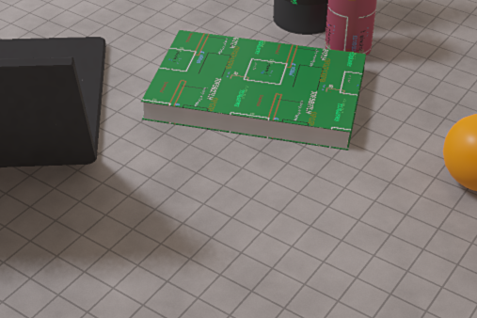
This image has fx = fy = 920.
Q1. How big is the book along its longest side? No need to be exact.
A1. 21 centimetres

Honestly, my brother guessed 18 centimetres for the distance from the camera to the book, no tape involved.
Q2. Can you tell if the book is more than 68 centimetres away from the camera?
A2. yes

